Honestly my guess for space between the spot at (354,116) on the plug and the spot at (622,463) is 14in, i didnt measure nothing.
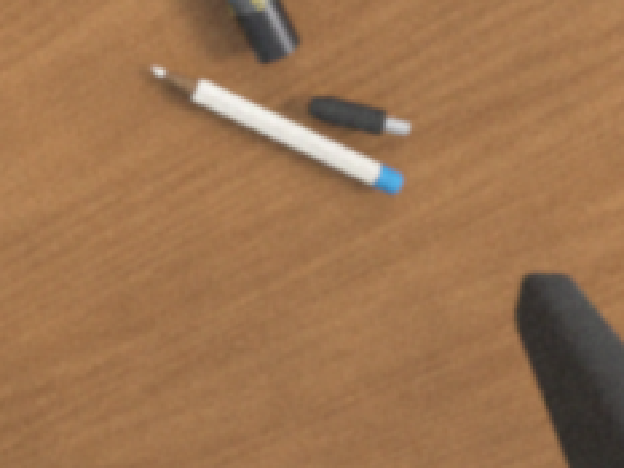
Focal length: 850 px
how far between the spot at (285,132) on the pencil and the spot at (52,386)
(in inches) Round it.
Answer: 7in
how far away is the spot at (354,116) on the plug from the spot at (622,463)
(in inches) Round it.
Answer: 10in
